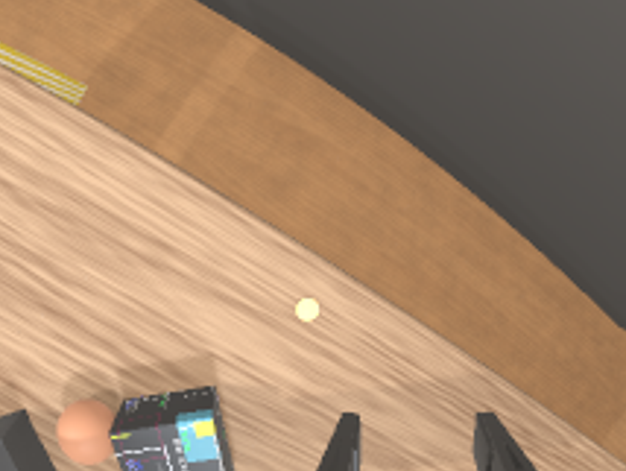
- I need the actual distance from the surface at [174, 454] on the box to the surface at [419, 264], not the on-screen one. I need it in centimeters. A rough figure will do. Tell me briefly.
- Somewhere around 97 cm.
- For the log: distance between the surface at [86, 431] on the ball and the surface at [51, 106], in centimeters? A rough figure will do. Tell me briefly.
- ~26 cm
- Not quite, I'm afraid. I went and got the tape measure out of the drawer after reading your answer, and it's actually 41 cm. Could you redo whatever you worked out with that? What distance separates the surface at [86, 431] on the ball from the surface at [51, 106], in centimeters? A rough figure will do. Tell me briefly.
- From what you told me, 41 cm.
